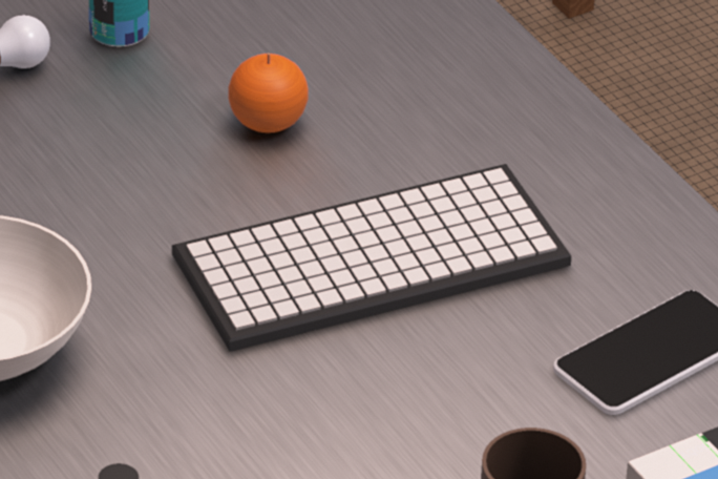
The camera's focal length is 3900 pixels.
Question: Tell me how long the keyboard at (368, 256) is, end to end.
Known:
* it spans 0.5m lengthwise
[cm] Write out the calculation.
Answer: Real size: about 50.0 cm (from the question)
No estimate is needed, so the answer is 50.0 cm.
